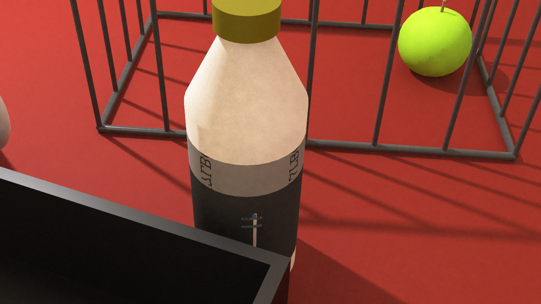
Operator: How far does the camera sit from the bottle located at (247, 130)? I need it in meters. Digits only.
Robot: 0.261
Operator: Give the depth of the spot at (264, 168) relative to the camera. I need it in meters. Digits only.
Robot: 0.277
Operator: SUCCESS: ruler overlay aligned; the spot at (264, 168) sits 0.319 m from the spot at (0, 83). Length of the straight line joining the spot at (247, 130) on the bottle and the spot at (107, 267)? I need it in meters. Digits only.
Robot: 0.121
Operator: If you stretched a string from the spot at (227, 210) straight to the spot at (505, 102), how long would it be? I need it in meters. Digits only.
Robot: 0.269
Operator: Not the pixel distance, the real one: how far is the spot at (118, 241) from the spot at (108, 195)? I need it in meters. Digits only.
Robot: 0.107
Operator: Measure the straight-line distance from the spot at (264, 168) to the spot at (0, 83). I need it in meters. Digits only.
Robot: 0.319
